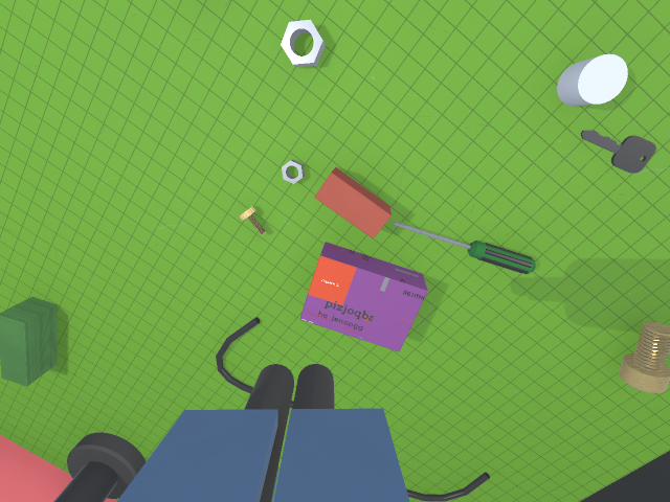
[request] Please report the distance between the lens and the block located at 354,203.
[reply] around 25.3 centimetres
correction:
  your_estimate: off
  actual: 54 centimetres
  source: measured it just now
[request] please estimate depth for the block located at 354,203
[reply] 54 centimetres
